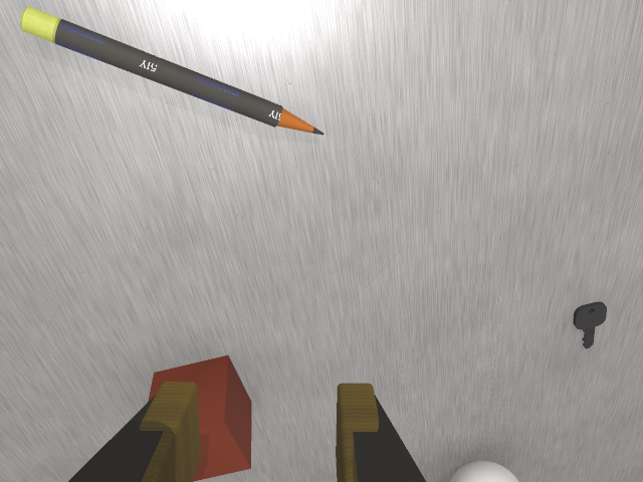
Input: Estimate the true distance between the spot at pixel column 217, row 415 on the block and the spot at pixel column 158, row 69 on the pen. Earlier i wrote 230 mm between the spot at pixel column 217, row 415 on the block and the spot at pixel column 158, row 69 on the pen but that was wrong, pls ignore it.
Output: 188 mm.
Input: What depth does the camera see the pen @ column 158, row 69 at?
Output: 219 mm.
